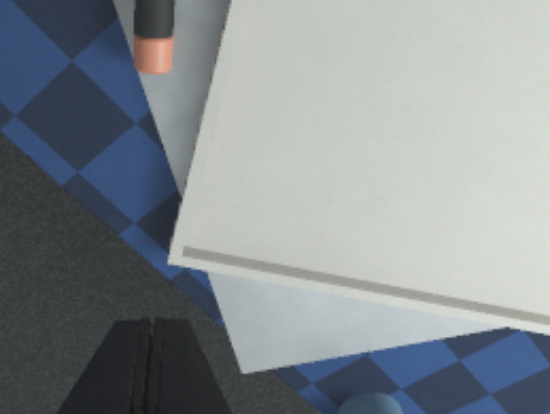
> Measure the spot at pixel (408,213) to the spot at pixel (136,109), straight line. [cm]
Approx. 12.5 centimeters.
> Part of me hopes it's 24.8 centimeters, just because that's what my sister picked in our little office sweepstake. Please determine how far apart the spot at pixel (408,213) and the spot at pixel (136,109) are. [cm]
Approx. 12.5 centimeters.
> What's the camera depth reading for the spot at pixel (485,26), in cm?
Approx. 18.4 centimeters.
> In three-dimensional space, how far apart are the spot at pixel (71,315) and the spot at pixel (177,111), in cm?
Approx. 104.7 centimeters.
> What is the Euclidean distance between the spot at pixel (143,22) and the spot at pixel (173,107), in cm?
Approx. 3.9 centimeters.
